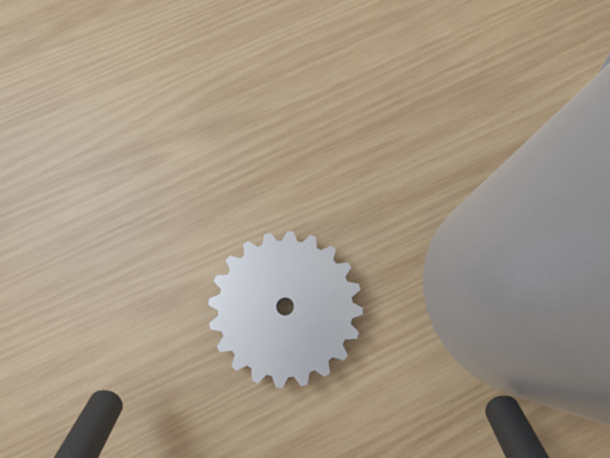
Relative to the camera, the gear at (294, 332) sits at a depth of 5.1 in.
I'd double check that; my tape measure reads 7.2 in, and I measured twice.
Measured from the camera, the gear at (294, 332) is 7.2 in away.
